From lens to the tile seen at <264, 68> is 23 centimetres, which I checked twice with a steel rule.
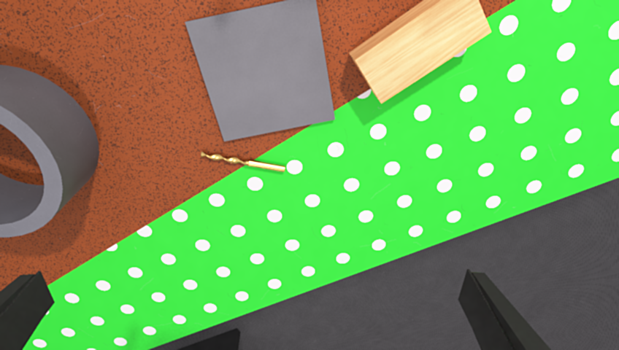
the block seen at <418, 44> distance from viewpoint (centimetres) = 20.9
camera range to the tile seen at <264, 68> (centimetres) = 23
